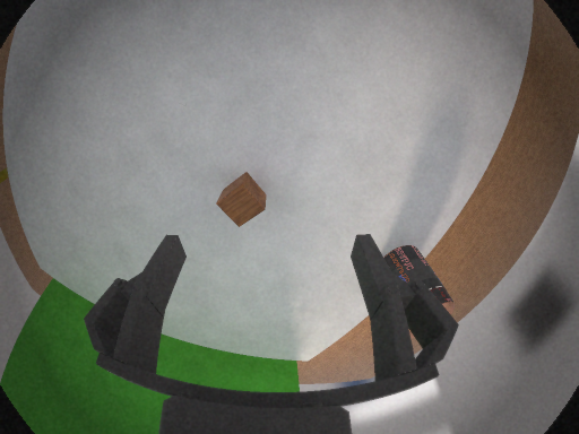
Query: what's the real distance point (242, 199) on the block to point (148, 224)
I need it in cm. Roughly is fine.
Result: 14 cm
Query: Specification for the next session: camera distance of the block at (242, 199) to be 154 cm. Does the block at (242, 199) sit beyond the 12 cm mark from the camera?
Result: yes
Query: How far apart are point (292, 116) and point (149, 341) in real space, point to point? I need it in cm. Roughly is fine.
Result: 19 cm
